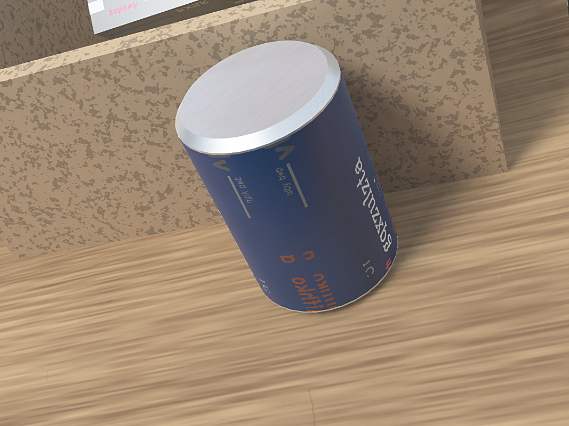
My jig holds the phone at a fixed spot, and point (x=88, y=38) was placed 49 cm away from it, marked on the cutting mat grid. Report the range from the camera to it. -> 49 cm
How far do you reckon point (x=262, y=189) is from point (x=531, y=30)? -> 20.7 cm
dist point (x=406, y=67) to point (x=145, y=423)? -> 16.9 cm
